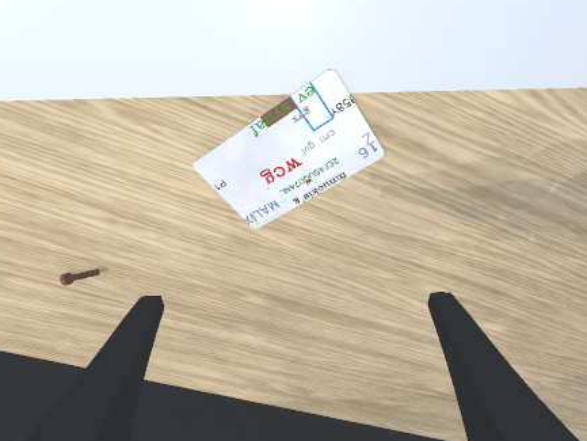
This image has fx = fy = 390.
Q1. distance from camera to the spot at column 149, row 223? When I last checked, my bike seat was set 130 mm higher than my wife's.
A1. 226 mm

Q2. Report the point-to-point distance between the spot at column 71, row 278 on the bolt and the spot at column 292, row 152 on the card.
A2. 165 mm

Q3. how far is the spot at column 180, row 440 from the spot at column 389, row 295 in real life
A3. 2456 mm

